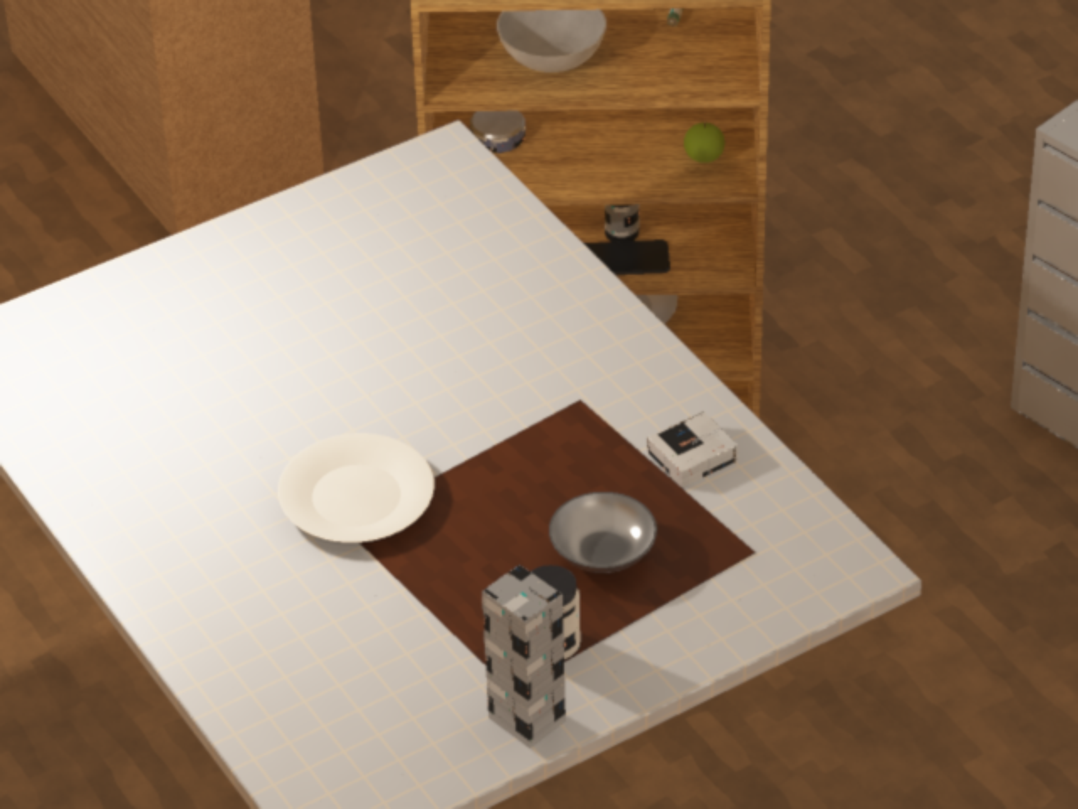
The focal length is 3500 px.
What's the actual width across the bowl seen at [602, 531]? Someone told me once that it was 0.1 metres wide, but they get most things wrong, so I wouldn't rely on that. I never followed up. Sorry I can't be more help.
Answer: 0.13 metres
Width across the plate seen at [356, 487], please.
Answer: 0.19 metres
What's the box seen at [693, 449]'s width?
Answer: 0.09 metres
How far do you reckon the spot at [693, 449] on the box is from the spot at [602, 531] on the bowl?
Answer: 0.17 metres
